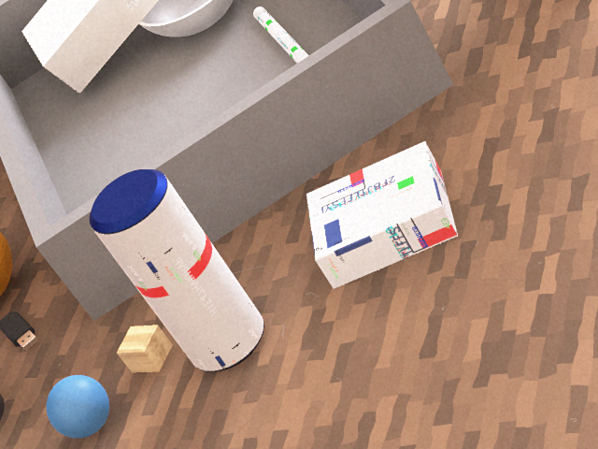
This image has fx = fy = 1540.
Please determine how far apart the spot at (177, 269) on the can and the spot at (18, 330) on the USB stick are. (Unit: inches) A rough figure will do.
9

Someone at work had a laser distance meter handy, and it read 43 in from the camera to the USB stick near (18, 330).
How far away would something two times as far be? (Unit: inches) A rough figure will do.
86

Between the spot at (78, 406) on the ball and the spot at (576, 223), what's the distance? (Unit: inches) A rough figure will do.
13

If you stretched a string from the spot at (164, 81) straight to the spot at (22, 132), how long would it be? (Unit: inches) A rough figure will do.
5

